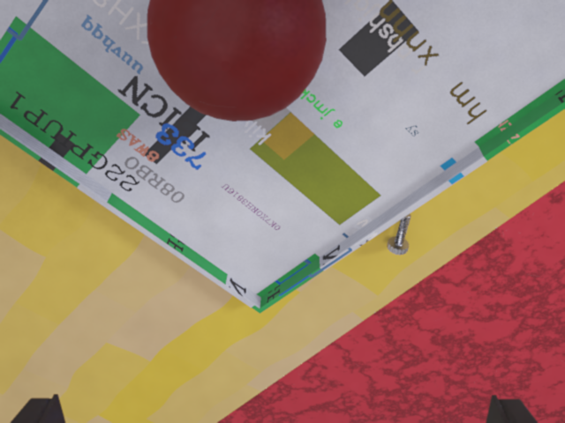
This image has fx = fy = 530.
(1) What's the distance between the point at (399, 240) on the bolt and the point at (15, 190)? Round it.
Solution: 22 centimetres
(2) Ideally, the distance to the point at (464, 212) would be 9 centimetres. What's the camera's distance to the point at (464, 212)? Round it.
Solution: 29 centimetres
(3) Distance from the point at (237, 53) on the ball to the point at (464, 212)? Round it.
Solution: 17 centimetres
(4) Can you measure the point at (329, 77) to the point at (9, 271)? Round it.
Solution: 24 centimetres
